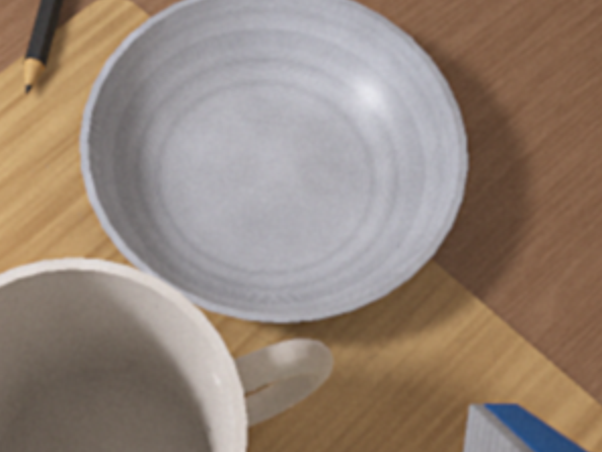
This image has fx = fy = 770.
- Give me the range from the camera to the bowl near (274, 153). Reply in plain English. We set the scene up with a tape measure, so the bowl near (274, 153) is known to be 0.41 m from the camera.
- 0.41 m from the camera.
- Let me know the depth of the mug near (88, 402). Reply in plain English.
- 0.339 m.
